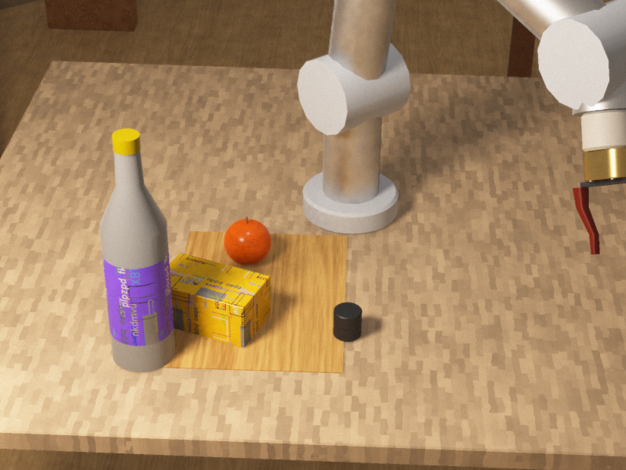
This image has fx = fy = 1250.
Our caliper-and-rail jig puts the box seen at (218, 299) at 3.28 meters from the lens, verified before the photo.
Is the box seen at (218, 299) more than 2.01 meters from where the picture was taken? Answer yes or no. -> Yes.
